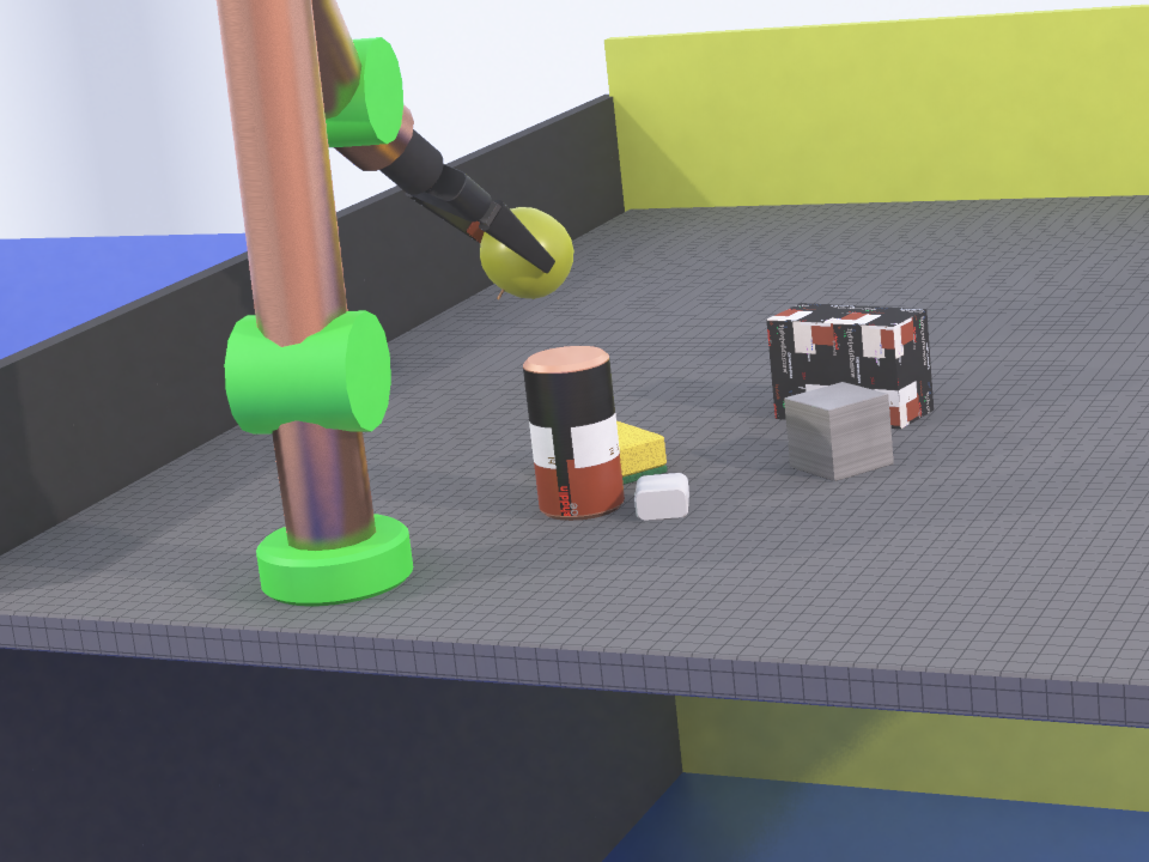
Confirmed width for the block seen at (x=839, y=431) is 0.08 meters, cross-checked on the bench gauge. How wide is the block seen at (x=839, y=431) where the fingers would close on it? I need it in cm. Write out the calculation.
Actual size ≈ 8.0 cm, as given
Answer: 8.0 cm
